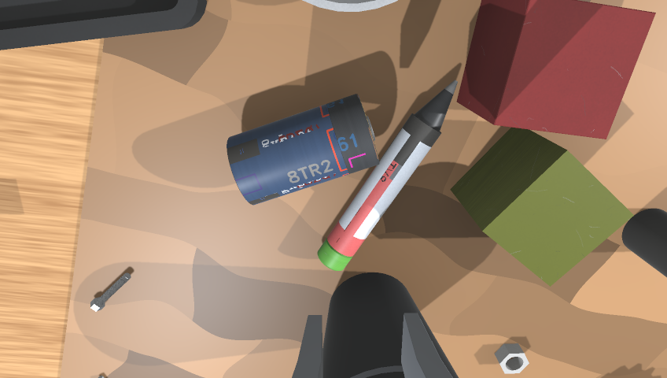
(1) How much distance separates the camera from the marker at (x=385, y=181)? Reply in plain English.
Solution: The distance between the lens and the marker at (x=385, y=181) is 199 millimeters.
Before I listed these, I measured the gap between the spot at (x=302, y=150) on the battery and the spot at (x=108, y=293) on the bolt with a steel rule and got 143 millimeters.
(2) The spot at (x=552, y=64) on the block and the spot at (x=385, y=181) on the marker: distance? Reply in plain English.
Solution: In the real scene, the spot at (x=552, y=64) on the block and the spot at (x=385, y=181) on the marker are separated by 83 millimeters, point to point.
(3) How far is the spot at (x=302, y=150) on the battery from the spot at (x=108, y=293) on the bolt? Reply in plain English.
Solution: Going straight from the spot at (x=302, y=150) on the battery to the spot at (x=108, y=293) on the bolt covers 143 millimeters.
